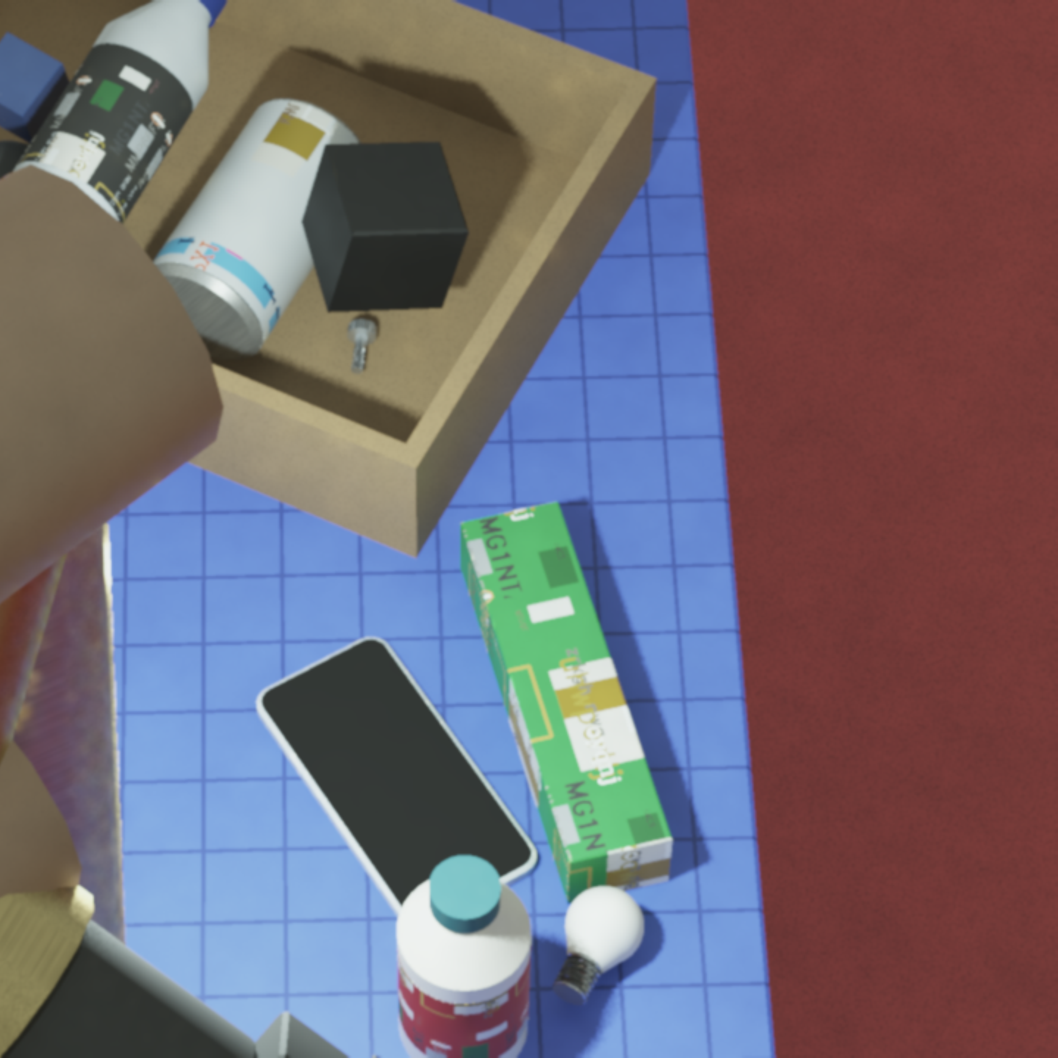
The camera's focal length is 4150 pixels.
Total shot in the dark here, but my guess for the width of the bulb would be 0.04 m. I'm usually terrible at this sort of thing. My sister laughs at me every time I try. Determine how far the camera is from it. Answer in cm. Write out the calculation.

Actual size: about 2.8 cm
Edges: (566, 919), (613, 964)
Apparent size = sqrt((613 - 566)^2 + (964 - 919)^2) = 65 px
Depth = focal length * actual size / apparent size = 4150 * 2.8 / 65 = 178.8 cm
